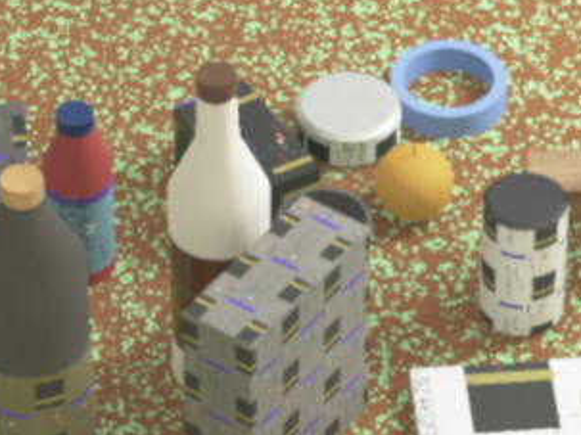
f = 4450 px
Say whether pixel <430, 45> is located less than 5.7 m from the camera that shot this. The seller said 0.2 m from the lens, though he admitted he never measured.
Yes
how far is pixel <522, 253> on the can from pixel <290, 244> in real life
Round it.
0.2 m
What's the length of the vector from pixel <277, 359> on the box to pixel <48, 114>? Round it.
0.5 m
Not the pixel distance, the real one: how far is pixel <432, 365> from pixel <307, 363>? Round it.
0.2 m
